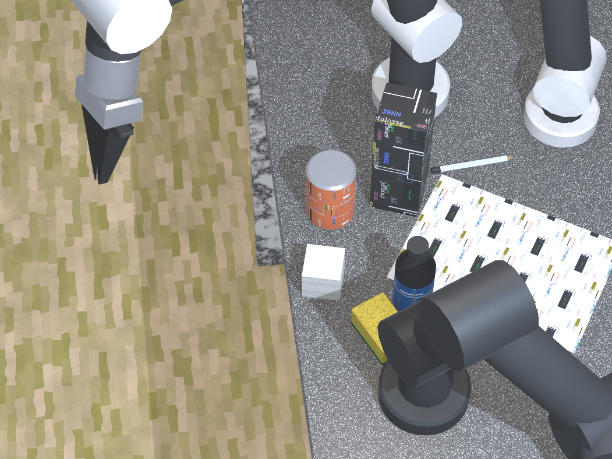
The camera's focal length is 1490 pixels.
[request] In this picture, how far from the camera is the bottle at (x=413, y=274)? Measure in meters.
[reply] 2.06
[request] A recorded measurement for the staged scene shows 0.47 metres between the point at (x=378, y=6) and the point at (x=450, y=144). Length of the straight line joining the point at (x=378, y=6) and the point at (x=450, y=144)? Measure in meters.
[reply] 0.47
